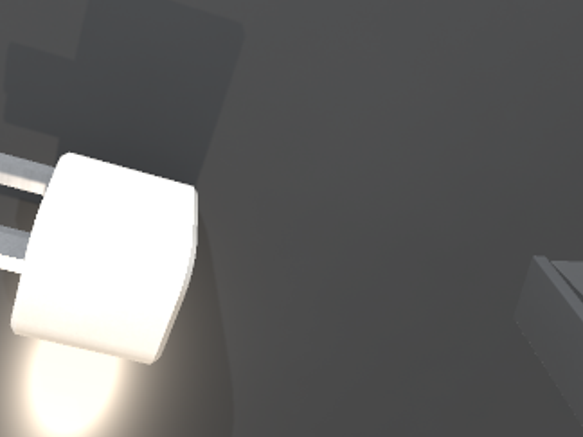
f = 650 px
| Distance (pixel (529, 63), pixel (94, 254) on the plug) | 11.4 centimetres |
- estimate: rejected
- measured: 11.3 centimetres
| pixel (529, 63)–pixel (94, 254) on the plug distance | 11.3 centimetres |
